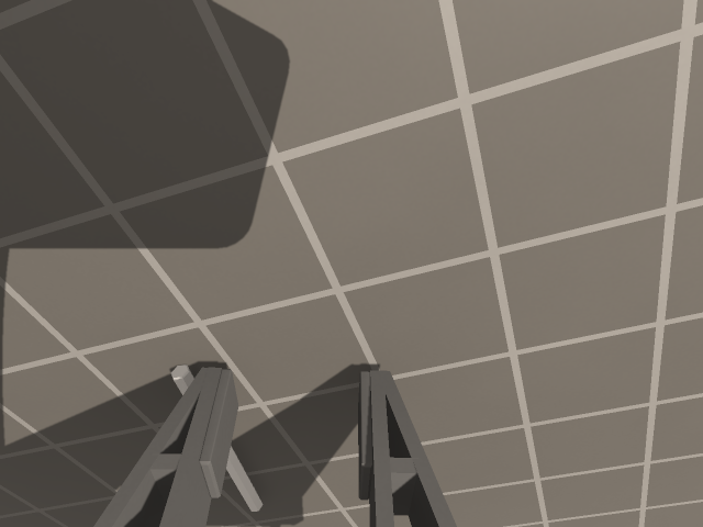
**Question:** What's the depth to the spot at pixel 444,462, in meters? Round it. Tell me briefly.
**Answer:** The depth is 0.15 meters.

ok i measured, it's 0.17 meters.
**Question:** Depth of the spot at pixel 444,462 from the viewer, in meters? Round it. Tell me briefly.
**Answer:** 0.17 meters, going by the figure you gave.

